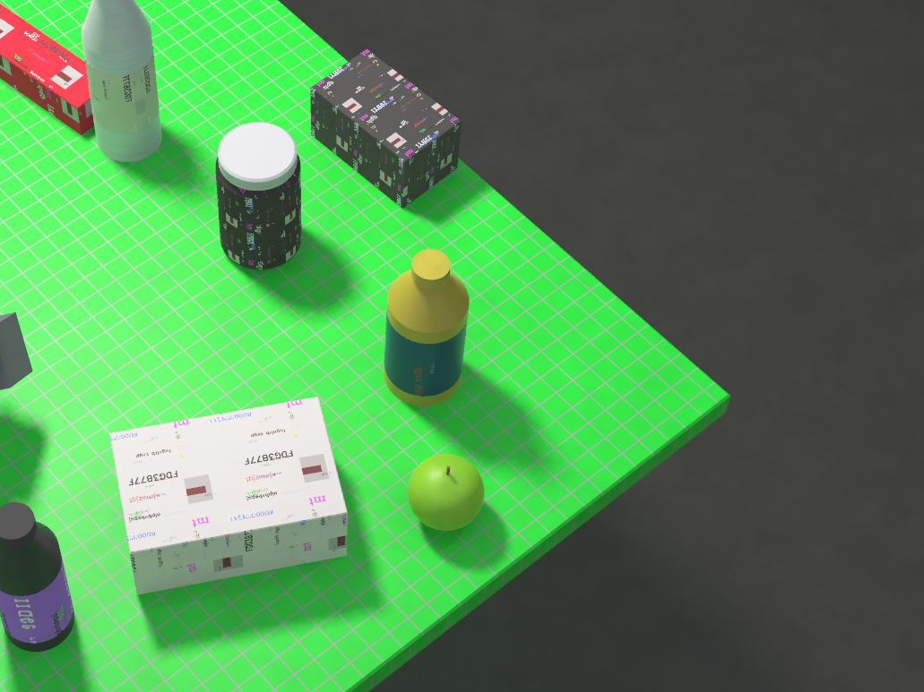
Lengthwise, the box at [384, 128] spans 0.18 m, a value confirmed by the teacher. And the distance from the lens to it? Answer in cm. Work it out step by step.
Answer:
Real span ≈ 18.0 cm (as stated)
Edges: (324, 78), (445, 176)
Span in the image = √((445 − 324)² + (176 − 78)²) = 156 px
Focal length ≈ 1890 px
Distance from the camera = focal length × real span / span in the image = 1890 × 18.0 / 156 = 218.1 cm
